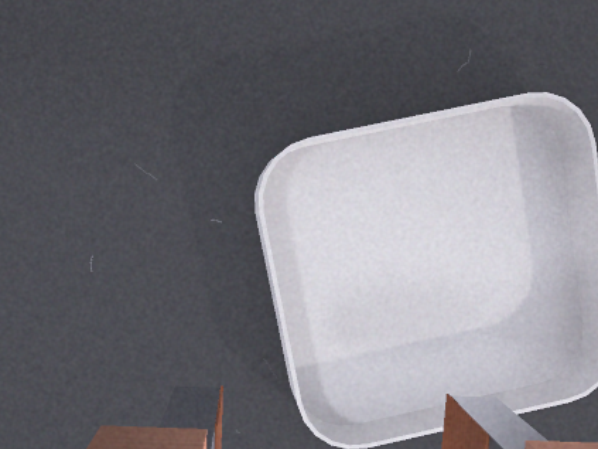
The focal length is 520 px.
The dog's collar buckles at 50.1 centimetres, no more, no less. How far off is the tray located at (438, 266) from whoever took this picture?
27.7 centimetres
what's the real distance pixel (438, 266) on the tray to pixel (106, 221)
17.1 centimetres
